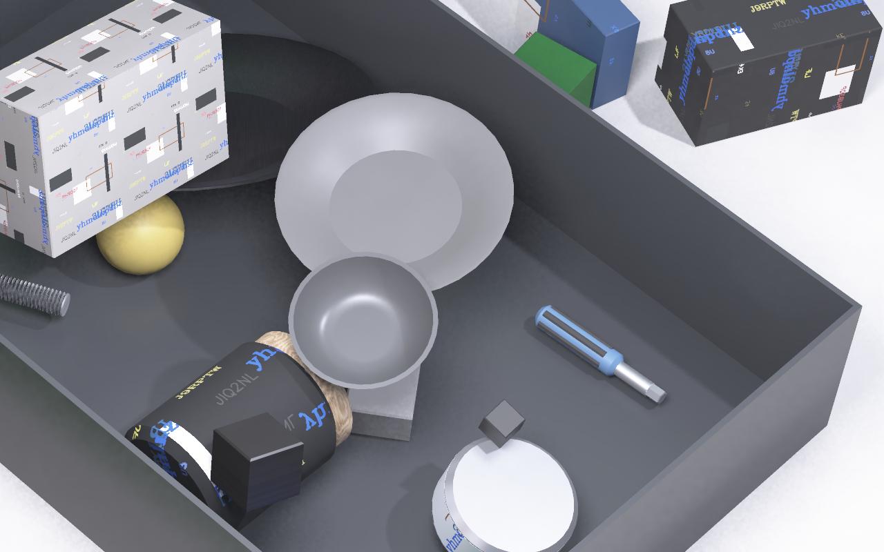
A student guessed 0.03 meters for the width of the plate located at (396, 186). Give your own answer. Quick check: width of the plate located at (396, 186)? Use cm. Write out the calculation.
Depth ≈ 206.6 cm
Edges: (280, 168), (512, 207)
Size in pixels = √((512 − 280)² + (207 − 168)²) = 235 px
Focal length ≈ 3310 px
Physical size = depth × size in pixels / focal length = 206.6 × 235 / 3310 = 14.7 cm
